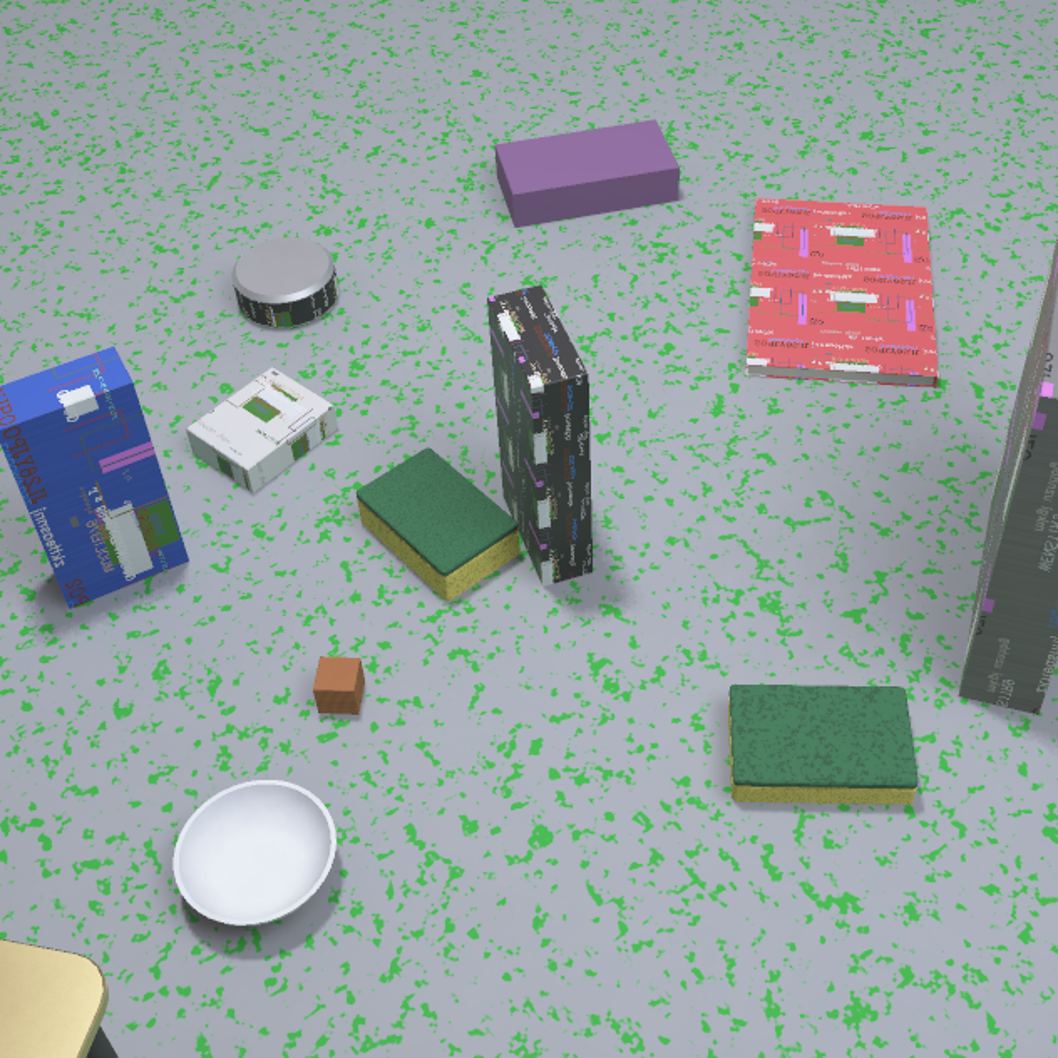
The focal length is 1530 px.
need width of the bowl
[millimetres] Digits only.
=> 94
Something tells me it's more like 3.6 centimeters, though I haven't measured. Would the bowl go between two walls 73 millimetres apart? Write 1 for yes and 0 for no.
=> 0
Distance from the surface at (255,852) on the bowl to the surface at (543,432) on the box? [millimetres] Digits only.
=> 312
